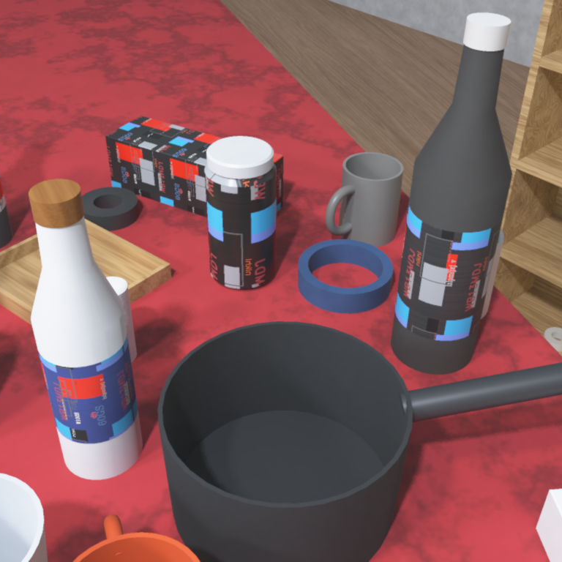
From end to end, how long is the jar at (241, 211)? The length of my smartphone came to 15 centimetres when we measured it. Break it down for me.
Depth: about 73.1 cm
Edge pixels: (240, 136), (240, 289)
Span in pixels = 289 - 136 = 153 px
Focal length: about 750 px
Physical span = depth * span in pixels / focal length = 73.1 * 153 / 750 = 14.9 cm
